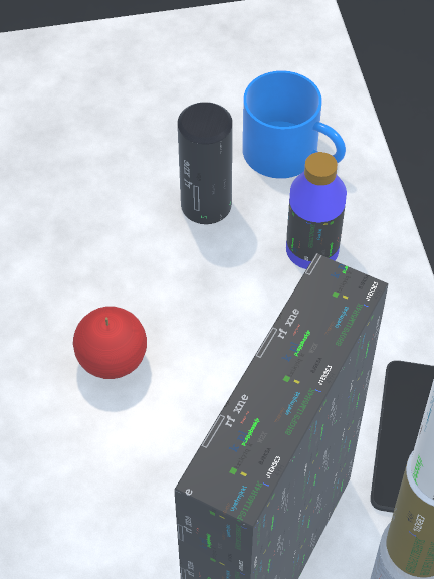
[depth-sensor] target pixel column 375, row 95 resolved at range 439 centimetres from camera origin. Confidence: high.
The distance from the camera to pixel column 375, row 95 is 439 centimetres.
